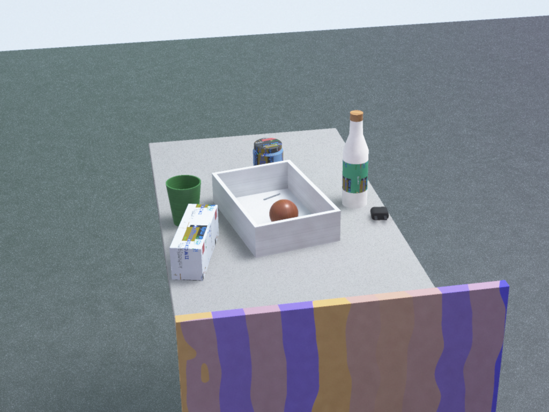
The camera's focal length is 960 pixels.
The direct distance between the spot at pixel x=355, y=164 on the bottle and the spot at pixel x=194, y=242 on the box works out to 0.46 metres.
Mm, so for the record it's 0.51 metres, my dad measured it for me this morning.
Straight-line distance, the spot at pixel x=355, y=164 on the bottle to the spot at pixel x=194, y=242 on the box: 0.51 metres.
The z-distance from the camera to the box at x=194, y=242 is 2.17 metres.
